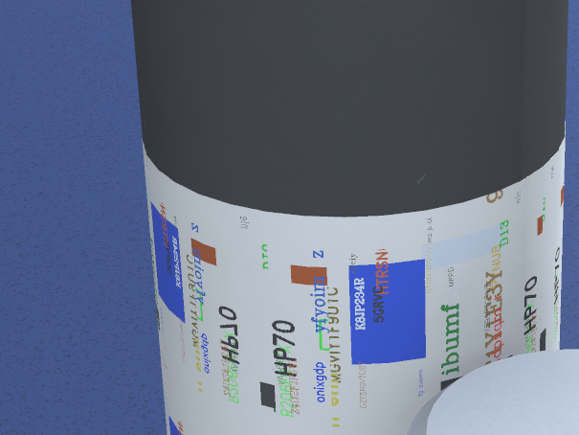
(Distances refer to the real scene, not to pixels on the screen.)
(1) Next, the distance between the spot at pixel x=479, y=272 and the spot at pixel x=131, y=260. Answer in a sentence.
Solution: Measured in 3D, the distance from the spot at pixel x=479, y=272 to the spot at pixel x=131, y=260 is 32.8 cm.
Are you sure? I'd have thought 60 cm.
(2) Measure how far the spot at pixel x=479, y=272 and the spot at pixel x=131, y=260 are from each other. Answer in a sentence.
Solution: The distance from the spot at pixel x=479, y=272 to the spot at pixel x=131, y=260 is 32.8 cm.
